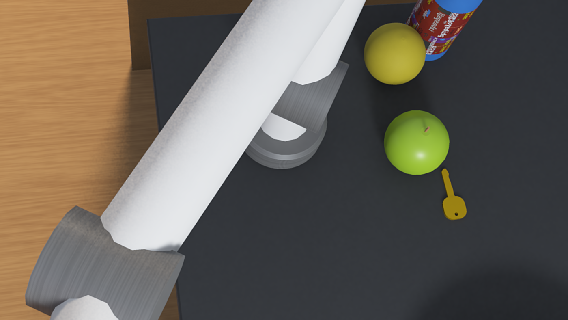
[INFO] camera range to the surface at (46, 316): 146.4 centimetres
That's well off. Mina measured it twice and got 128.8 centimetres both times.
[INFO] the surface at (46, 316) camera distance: 128.8 centimetres
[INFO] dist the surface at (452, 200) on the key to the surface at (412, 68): 13 centimetres
